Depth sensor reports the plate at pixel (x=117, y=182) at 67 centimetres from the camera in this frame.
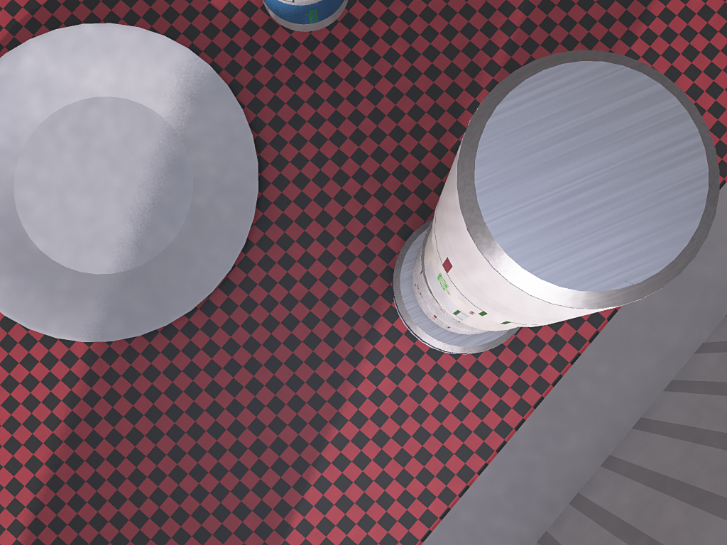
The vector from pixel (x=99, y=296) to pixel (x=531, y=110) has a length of 45 centimetres.
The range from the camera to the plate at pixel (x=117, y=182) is 67 centimetres.
